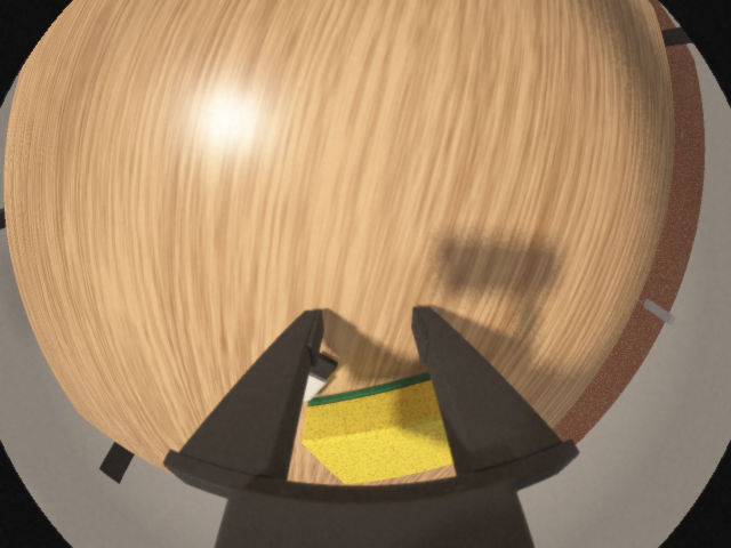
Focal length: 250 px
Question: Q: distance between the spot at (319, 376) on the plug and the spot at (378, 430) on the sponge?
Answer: 43 mm

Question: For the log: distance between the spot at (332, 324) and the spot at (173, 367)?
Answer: 128 mm

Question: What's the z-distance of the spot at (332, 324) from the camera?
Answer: 121 mm

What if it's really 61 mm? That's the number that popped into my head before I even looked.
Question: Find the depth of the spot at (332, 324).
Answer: 121 mm

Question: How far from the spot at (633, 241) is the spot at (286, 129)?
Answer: 243 mm

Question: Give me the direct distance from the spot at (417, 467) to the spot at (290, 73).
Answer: 225 mm

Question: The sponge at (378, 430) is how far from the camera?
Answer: 107 mm

